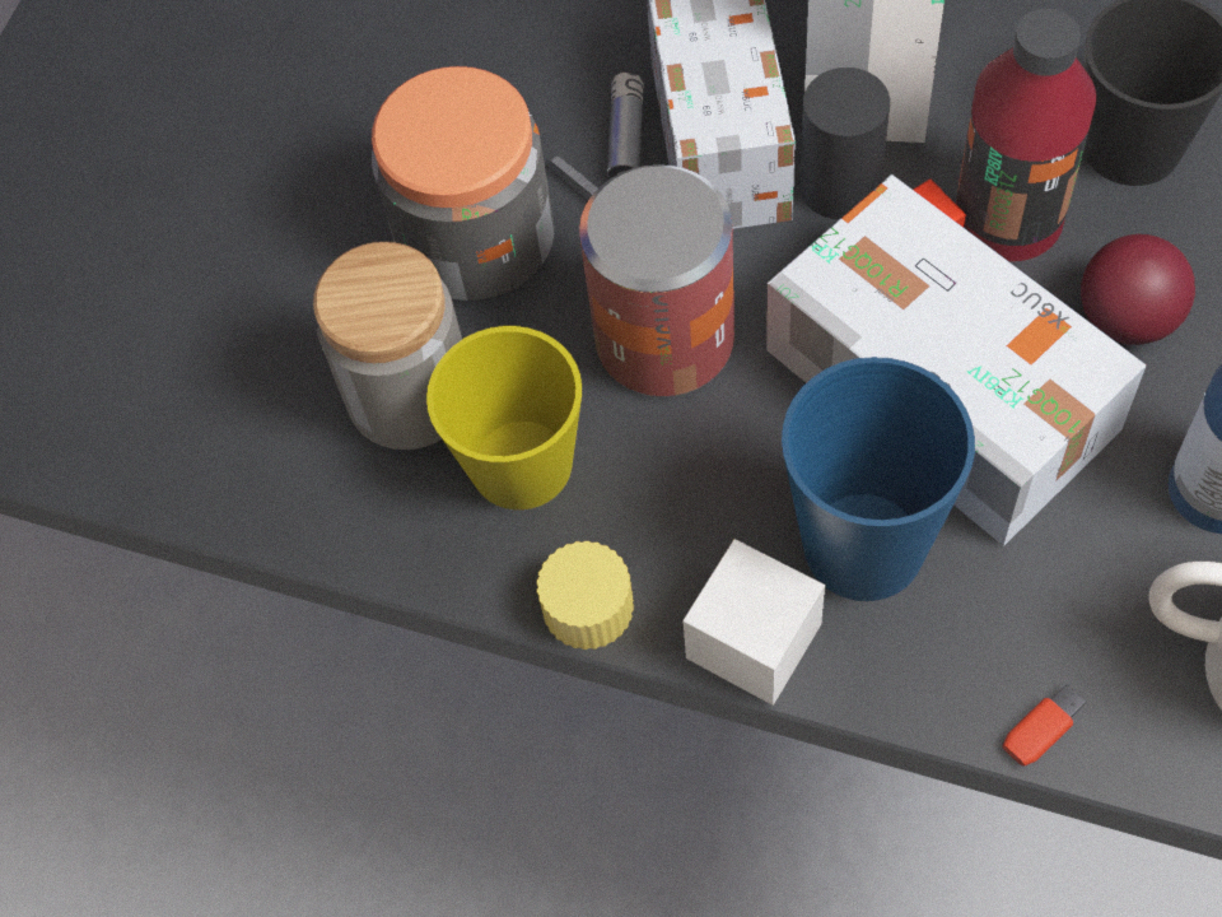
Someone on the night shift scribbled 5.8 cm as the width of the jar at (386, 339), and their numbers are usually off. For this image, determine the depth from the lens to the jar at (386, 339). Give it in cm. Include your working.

True size ≈ 6.5 cm
Edge pixels: (331, 369), (456, 322)
Size in the image = sqrt((456 - 331)^2 + (369 - 322)^2) = 134 px
Focal length ≈ 1820 px
Distance = focal length * true size / size in the image = 1820 * 6.5 / 134 = 88.3 cm
